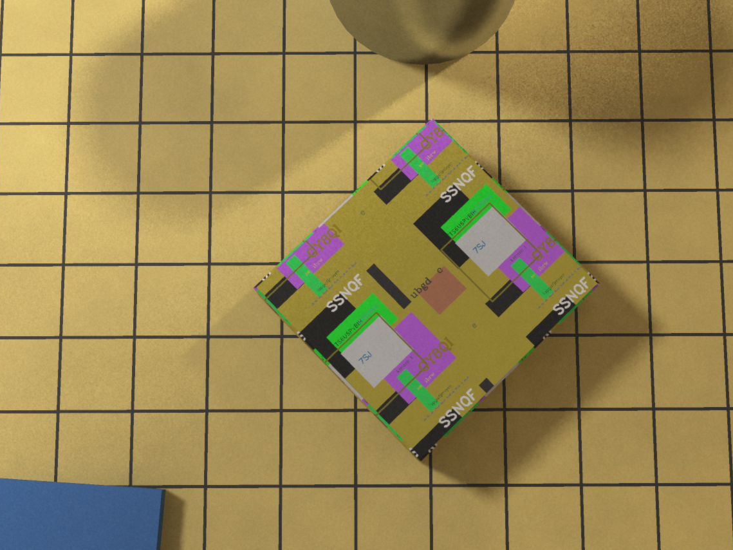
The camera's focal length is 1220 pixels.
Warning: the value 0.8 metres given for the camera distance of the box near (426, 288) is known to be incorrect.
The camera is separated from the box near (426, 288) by 0.414 metres.
